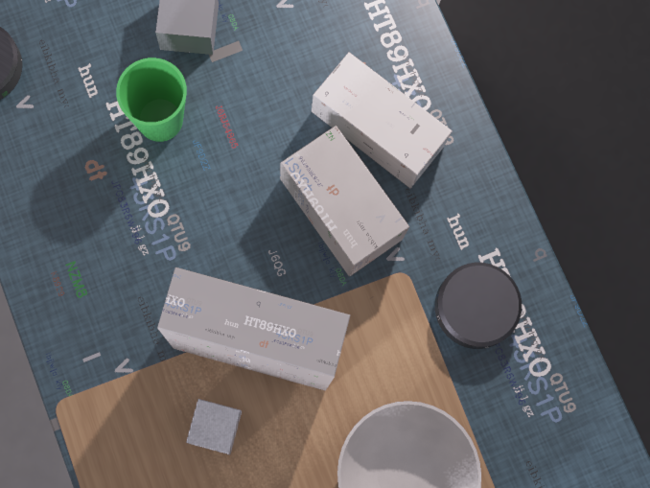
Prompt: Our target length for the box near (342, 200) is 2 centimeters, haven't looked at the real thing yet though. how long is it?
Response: 13 centimeters

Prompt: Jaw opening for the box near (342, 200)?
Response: 8 centimeters

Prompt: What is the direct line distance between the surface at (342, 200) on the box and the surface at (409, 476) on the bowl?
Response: 28 centimeters

